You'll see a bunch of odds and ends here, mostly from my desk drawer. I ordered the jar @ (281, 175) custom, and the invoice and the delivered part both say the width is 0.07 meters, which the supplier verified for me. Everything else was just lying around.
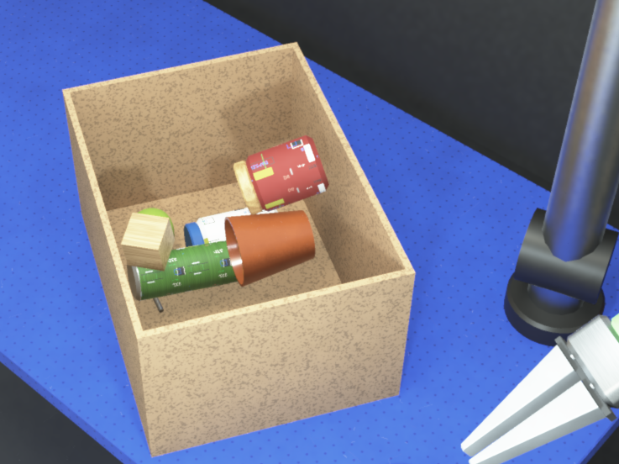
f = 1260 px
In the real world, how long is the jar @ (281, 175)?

It's 0.1 meters long.

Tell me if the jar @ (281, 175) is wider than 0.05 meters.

Yes.

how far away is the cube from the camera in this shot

1.54 meters.

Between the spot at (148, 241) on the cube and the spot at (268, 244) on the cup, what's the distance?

I get 0.15 meters.

